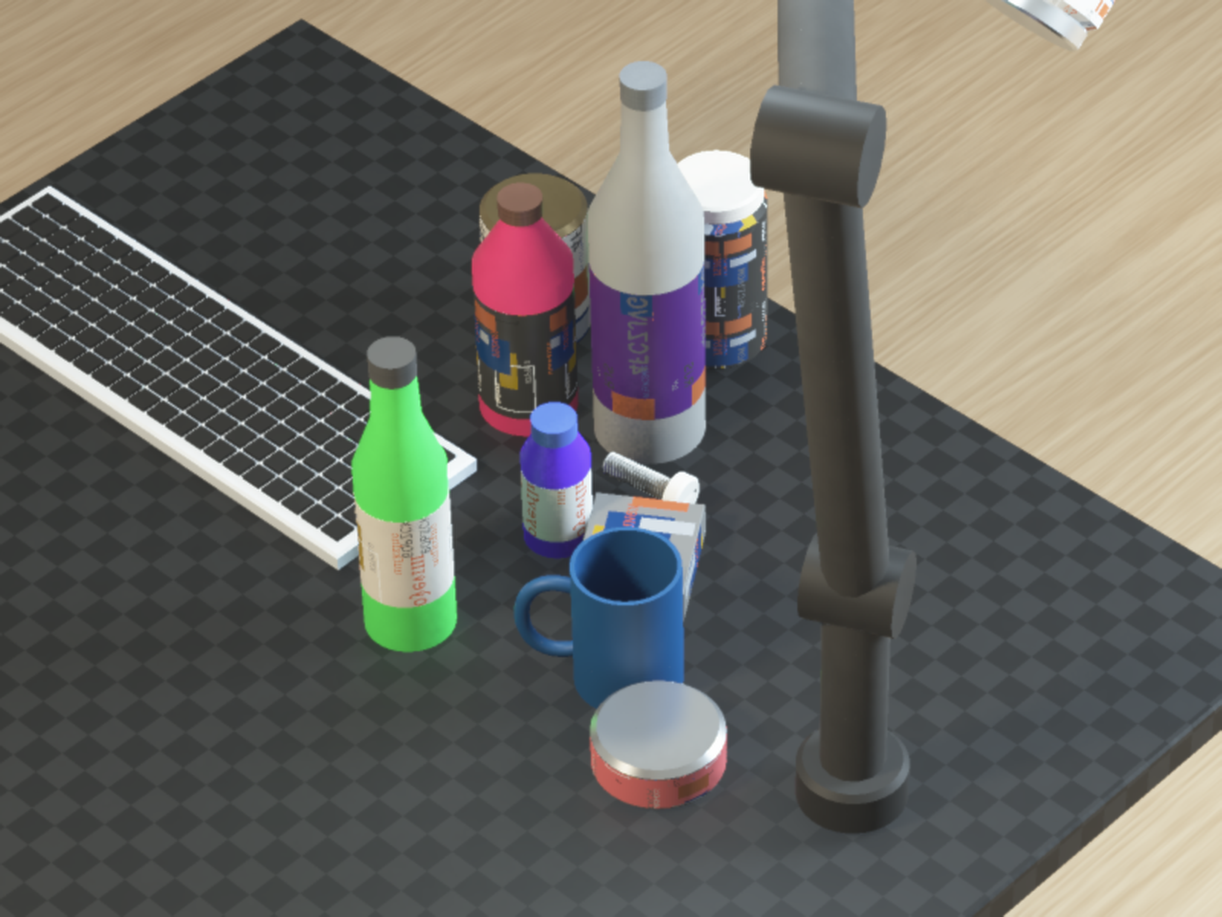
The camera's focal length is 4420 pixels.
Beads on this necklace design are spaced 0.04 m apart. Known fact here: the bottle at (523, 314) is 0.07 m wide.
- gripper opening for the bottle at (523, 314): 0.07 m.
